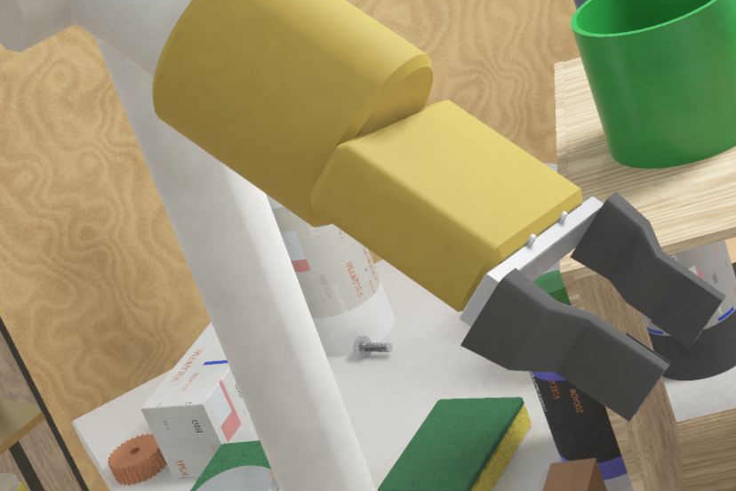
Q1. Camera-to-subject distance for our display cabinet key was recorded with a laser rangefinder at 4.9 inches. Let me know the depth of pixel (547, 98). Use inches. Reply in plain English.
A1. It's 70.6 inches away.

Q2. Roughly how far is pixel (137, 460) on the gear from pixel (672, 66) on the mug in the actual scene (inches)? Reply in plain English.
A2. Straight line: 26.9 inches.

